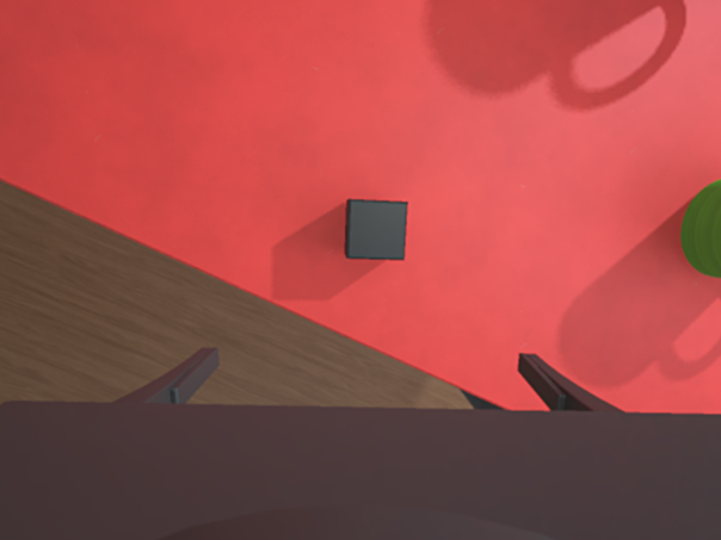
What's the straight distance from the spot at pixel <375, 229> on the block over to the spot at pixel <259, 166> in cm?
8.8 cm
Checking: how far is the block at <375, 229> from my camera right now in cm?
21.4 cm
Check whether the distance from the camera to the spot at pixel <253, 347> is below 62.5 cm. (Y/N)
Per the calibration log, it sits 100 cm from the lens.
N
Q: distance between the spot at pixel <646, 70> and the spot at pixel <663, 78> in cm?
1.3 cm
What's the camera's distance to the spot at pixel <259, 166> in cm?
23.4 cm
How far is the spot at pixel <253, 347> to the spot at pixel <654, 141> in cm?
94.4 cm
